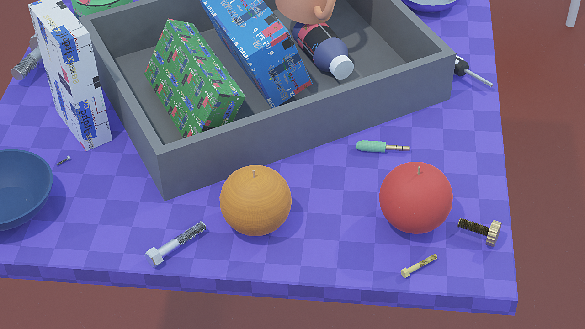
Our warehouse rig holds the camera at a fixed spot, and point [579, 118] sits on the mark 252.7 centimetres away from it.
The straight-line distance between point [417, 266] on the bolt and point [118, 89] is 42.1 centimetres.
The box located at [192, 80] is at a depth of 108.1 centimetres.
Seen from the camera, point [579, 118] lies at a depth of 252.7 centimetres.
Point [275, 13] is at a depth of 130.7 centimetres.
